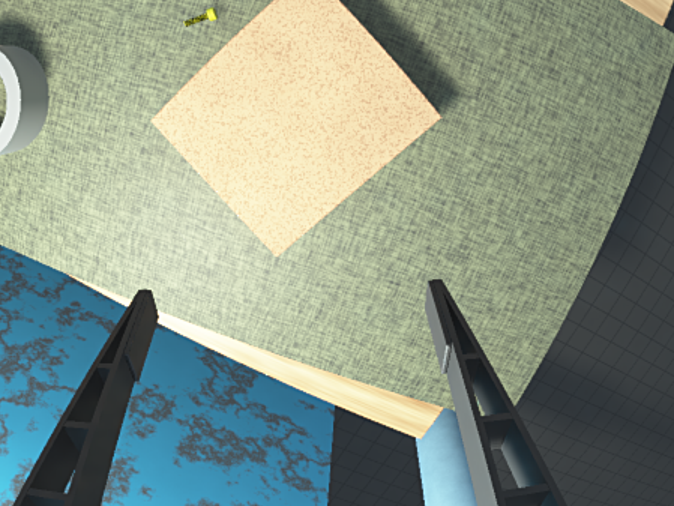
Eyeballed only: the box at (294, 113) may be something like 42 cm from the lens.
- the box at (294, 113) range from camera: 38.4 cm
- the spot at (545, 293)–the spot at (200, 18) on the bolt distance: 40 cm
